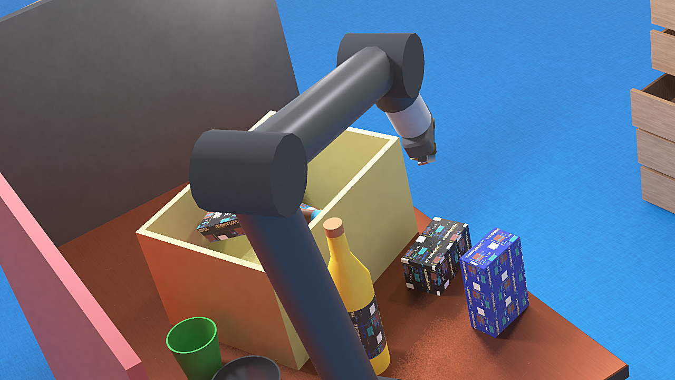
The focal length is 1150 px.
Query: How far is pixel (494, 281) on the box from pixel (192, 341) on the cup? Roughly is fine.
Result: Looks like 0.5 meters.
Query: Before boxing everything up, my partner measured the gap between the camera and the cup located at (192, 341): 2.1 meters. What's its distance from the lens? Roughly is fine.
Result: It's 2.1 meters away.
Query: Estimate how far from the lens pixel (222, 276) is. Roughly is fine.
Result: 2 meters.
